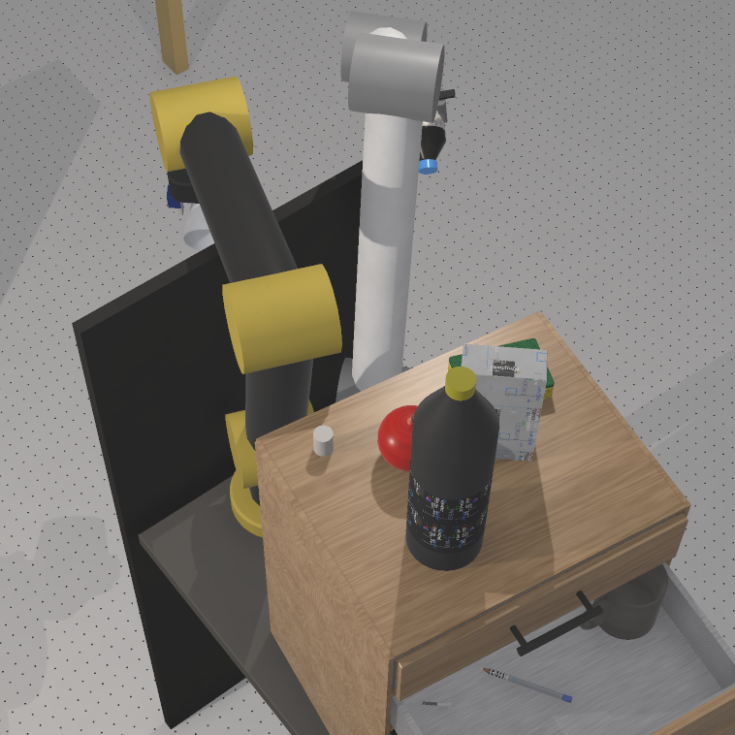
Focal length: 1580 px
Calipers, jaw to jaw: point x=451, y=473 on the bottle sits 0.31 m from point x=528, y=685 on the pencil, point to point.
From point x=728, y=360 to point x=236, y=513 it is 1.15 m.
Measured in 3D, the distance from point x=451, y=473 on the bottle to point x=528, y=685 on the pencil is 0.31 m.
